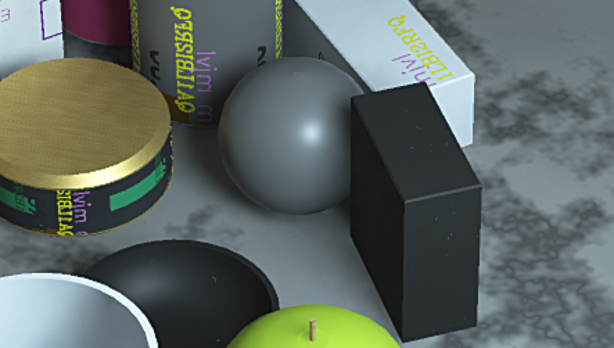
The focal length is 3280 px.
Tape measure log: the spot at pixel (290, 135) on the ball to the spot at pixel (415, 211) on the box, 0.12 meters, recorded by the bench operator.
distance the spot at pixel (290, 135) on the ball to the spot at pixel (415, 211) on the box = 0.12 meters
